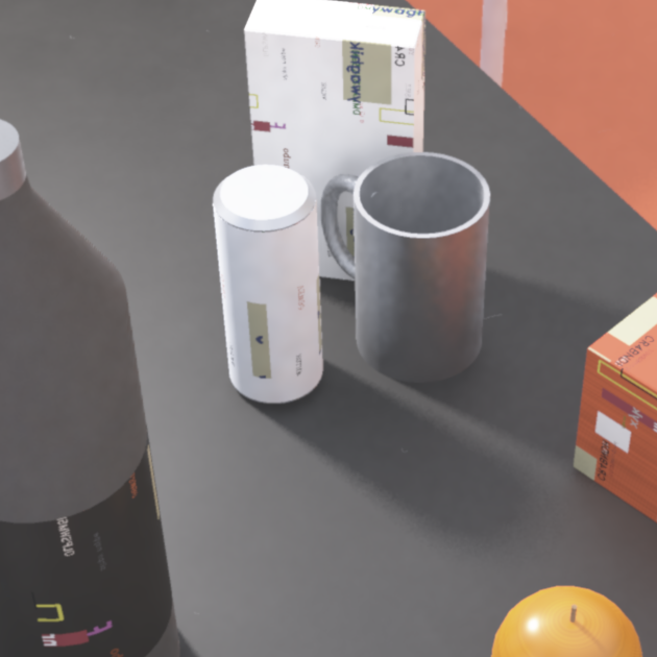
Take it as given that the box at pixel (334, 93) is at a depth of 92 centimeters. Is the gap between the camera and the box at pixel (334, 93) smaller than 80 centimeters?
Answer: no
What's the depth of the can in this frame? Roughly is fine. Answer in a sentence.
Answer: The depth of the can is 87 centimeters.
